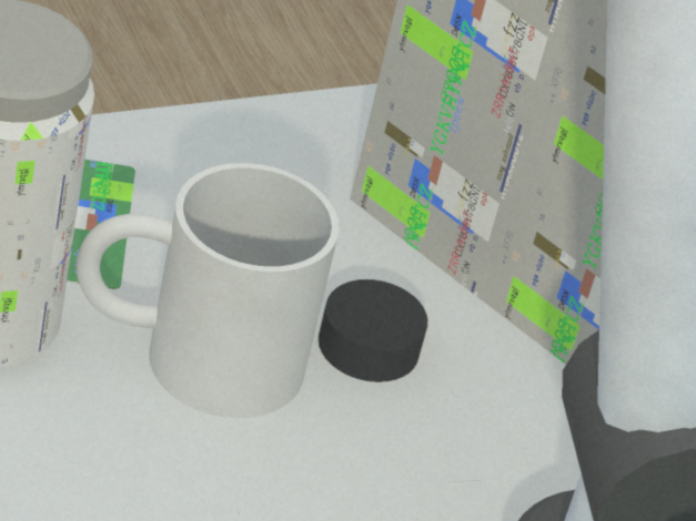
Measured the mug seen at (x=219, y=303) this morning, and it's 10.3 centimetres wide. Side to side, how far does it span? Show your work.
Physical size ≈ 10.3 cm (from the question)
Answer: 10.3 cm
